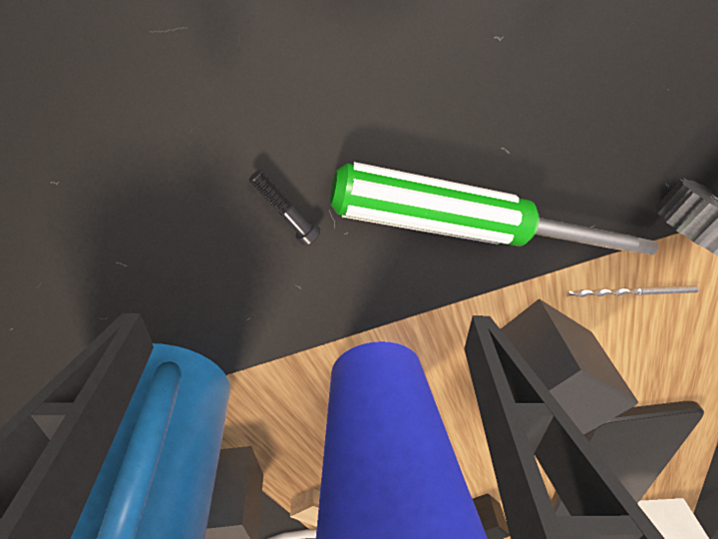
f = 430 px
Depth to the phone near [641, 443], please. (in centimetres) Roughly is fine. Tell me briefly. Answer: The depth of the phone near [641, 443] is 29 centimetres.
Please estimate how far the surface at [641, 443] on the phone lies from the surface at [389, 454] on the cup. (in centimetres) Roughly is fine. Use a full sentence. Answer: The distance from the surface at [641, 443] on the phone to the surface at [389, 454] on the cup is 22 centimetres.
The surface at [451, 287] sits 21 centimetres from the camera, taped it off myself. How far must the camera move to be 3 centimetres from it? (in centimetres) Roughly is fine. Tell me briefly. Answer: It works out to 18 centimetres.
